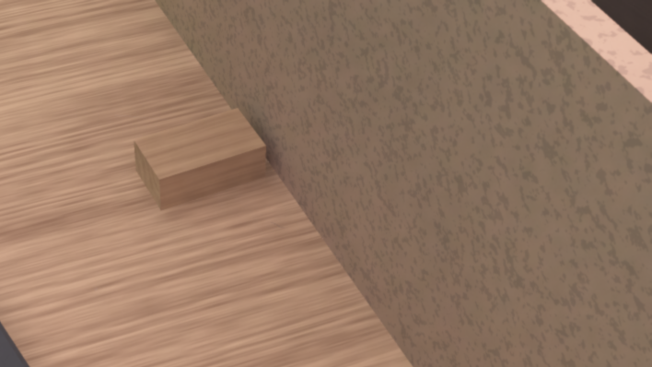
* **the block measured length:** 5 cm
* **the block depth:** 48.6 cm
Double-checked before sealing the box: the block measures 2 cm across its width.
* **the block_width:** 2 cm
